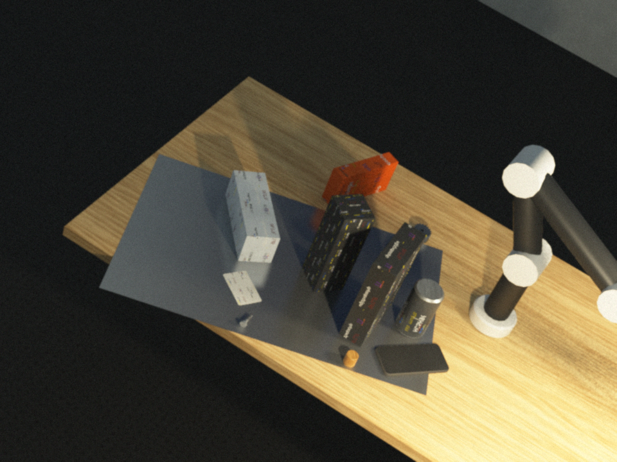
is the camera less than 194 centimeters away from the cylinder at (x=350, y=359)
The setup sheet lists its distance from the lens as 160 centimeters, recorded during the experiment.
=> Yes.
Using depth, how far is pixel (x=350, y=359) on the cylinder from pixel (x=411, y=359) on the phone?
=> 11 centimeters.
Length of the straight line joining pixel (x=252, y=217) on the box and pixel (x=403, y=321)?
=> 28 centimeters.
